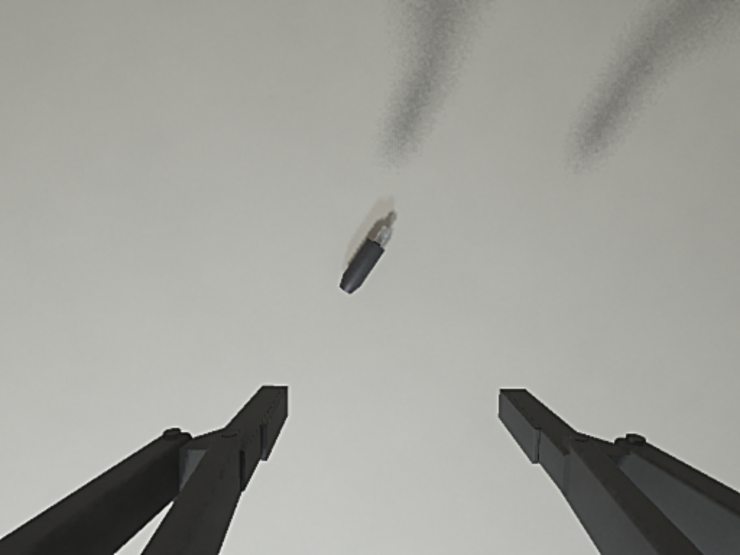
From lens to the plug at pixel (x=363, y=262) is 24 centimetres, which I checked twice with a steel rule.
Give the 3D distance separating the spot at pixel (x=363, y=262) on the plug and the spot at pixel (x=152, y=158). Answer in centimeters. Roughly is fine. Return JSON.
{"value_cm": 13}
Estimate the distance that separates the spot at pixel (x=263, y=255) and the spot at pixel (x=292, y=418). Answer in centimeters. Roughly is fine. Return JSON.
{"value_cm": 10}
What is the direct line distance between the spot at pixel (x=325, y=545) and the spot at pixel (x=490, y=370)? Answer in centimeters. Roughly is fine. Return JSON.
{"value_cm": 15}
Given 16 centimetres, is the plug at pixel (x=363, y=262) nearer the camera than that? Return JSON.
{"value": false}
